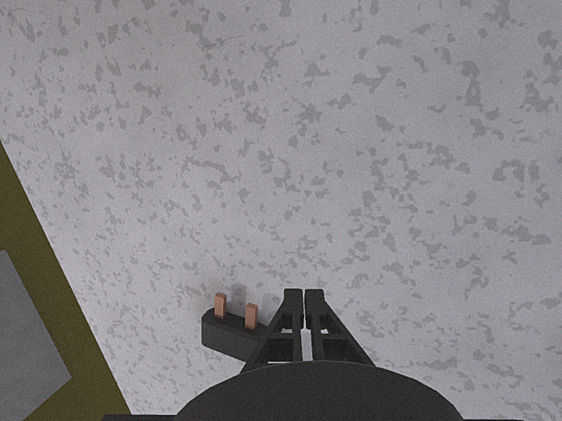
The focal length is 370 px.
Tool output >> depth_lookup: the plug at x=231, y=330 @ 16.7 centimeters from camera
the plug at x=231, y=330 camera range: 16.7 centimeters
